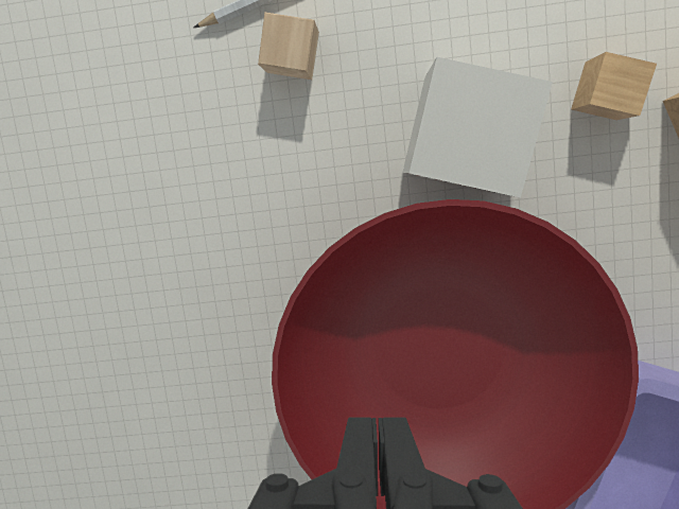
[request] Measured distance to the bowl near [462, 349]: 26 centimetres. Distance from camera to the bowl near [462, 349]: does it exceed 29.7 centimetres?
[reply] No.
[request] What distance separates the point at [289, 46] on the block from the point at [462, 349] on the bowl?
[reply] 16.3 centimetres.
